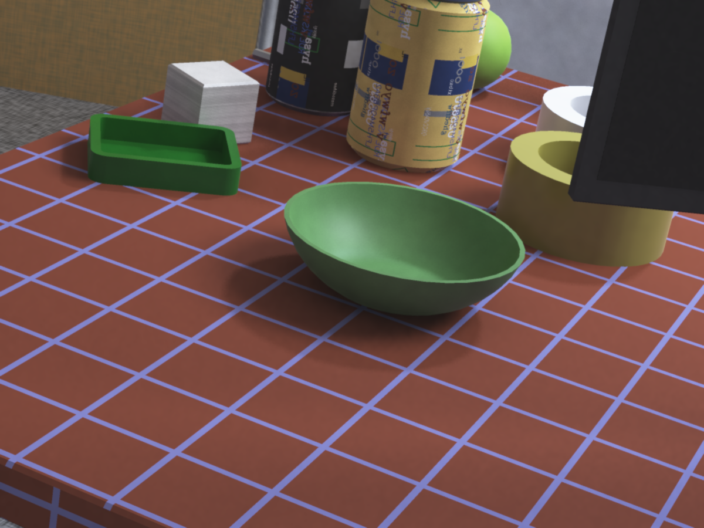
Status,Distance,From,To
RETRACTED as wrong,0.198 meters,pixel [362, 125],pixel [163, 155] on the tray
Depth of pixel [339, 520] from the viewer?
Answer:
0.704 meters
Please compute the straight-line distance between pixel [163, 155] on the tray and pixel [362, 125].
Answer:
0.143 meters
